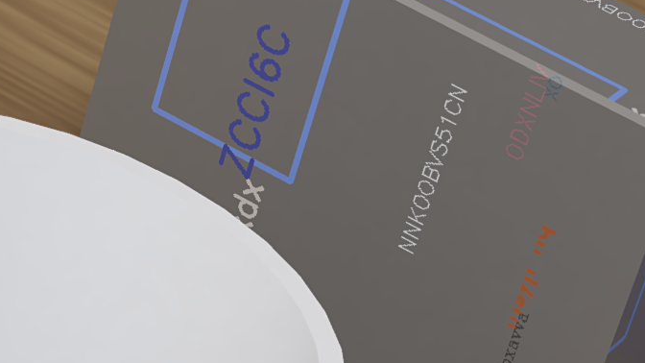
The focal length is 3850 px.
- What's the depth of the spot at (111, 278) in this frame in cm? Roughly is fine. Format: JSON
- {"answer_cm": 47}
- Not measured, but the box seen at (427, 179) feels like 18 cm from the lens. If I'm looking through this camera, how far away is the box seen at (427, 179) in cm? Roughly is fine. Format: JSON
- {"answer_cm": 49}
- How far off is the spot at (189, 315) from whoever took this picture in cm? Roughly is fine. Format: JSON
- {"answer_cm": 46}
